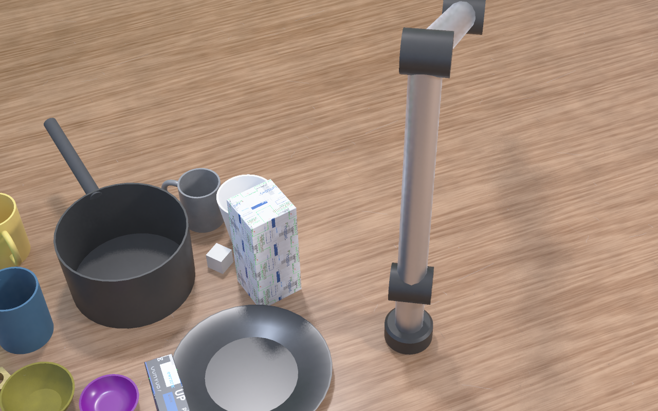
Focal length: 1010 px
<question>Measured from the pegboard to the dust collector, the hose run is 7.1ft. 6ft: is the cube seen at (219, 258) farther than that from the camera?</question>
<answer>no</answer>
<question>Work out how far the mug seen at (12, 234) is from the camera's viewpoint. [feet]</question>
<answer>5ft</answer>
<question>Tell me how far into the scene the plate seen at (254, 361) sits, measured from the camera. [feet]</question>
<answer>5ft</answer>
